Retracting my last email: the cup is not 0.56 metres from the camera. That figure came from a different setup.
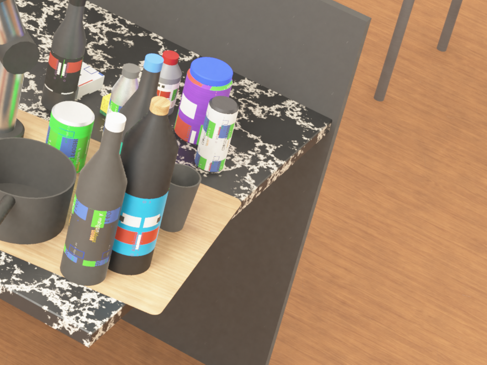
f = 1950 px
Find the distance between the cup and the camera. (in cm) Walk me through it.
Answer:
Real size ≈ 4.5 cm
Edges: (167, 195), (192, 202)
Size in pixels = √((192 − 167)² + (202 − 195)²) = 26 px
Depth = focal length × real size ÷ size in pixels = 1950 × 4.5 ÷ 26 = 337.5 cm
